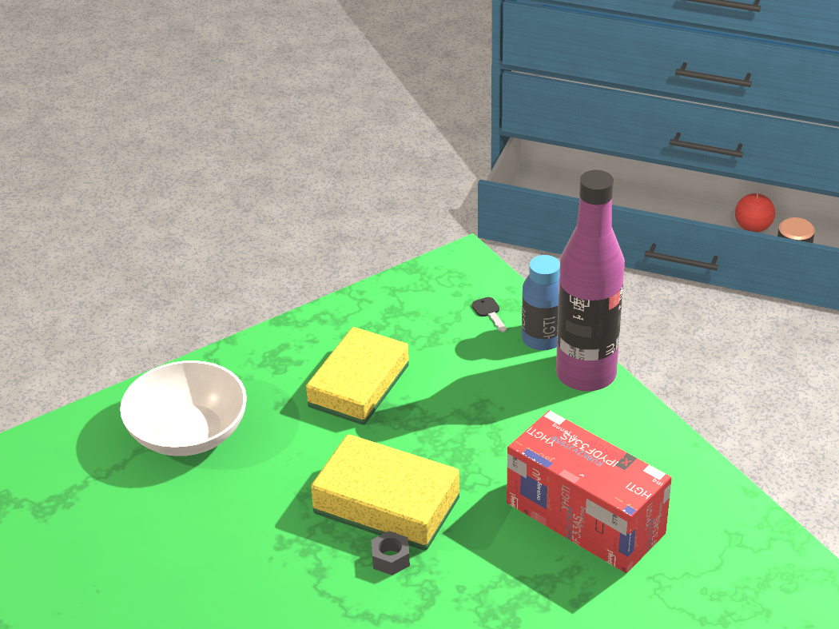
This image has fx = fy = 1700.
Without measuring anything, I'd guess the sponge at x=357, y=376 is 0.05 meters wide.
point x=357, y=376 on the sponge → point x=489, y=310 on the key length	0.18 meters
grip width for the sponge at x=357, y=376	0.07 meters
